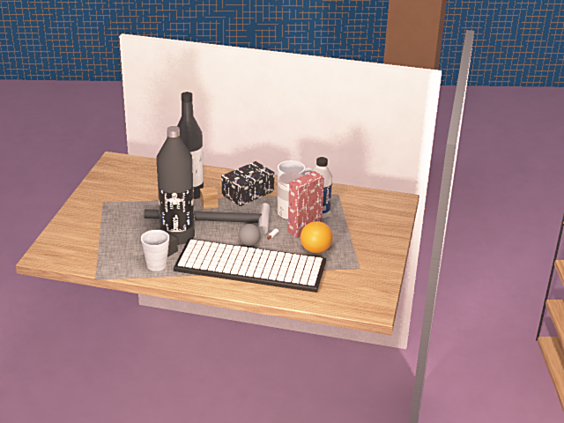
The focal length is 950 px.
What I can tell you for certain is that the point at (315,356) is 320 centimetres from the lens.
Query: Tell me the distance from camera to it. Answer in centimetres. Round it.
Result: 320
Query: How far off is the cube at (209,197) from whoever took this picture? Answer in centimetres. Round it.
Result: 257
